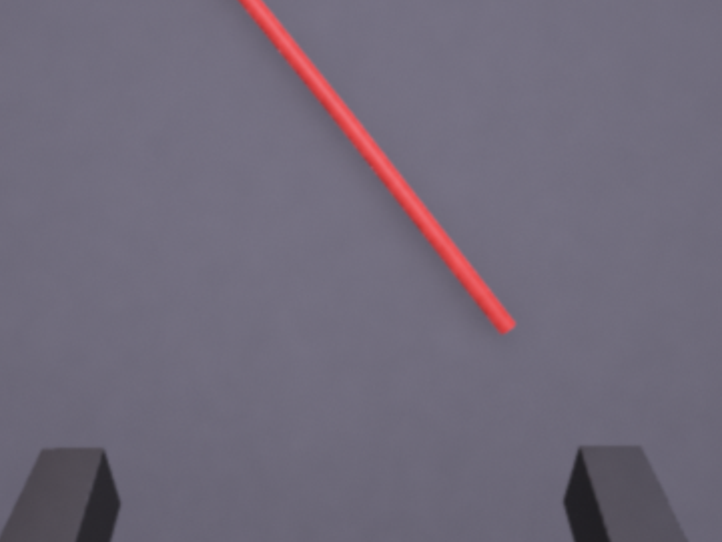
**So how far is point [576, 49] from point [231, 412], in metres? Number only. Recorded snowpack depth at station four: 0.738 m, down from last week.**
0.134

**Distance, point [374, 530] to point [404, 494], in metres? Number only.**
0.01

